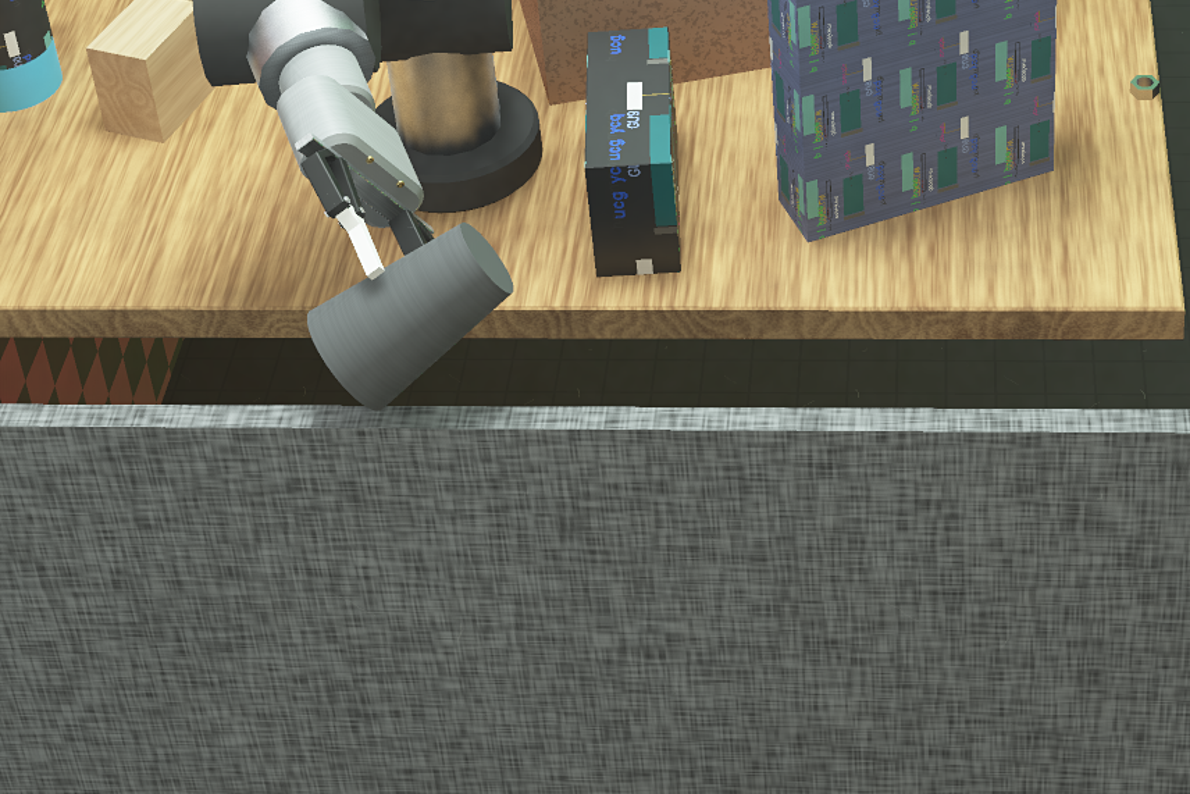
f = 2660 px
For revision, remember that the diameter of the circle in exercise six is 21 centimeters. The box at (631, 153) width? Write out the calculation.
Depth: about 184.5 cm
Opposite edges: (585, 153), (677, 151)
Span in pixels = sqrt((677 - 585)^2 + (153 - 151)^2) = 92 px
True span = depth * span in pixels / focal length = 184.5 * 92 / 2660 = 6.4 cm
